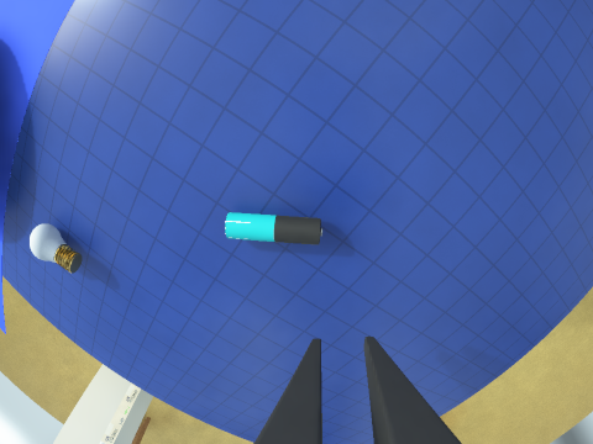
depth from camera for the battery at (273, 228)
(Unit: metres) 0.15 metres.
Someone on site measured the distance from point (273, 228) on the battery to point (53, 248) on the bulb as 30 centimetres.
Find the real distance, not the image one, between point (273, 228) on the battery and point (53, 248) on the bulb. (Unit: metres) 0.3 metres.
